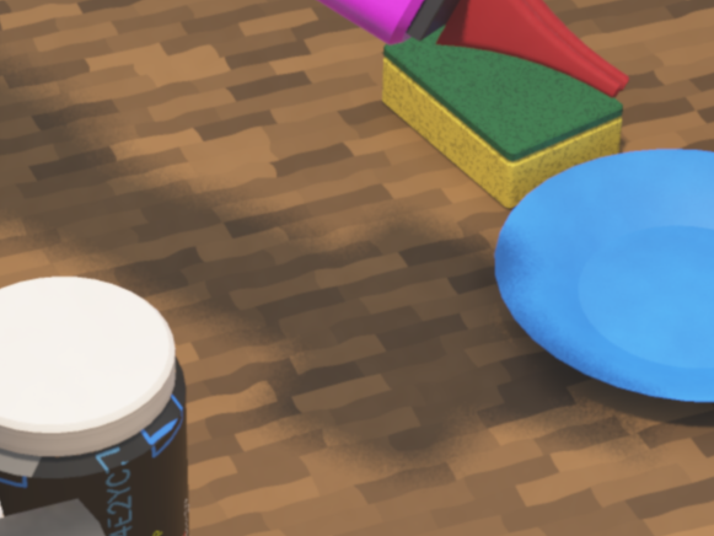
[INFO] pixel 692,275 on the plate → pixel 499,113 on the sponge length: 11.6 cm
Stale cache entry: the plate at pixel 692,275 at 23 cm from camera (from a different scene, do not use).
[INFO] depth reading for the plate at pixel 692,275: 131 cm
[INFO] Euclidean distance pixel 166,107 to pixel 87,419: 39.3 cm
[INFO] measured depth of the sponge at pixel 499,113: 135 cm
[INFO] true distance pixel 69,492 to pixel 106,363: 4.7 cm
